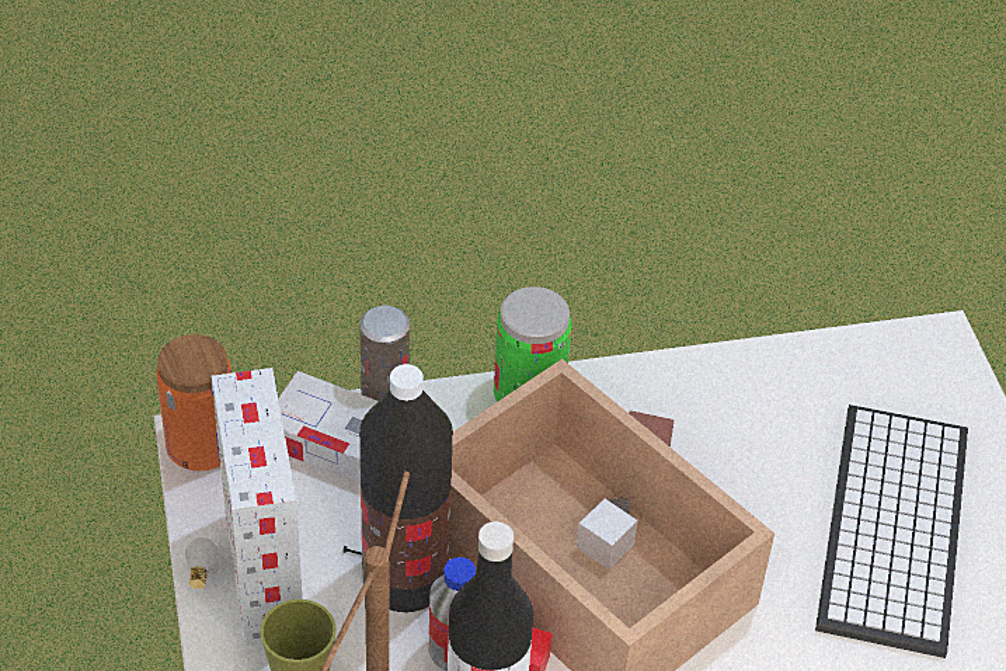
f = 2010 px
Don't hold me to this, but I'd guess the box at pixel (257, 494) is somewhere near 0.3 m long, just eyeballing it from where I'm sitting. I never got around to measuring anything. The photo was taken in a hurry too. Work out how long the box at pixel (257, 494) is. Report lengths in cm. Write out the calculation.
Depth ≈ 195.0 cm
Edge pixels: (243, 373), (273, 605)
Apparent span = sqrt((273 - 243)^2 + (605 - 373)^2) = 234 px
True span = depth * apparent span / focal length = 195.0 * 234 / 2010 = 22.7 cm
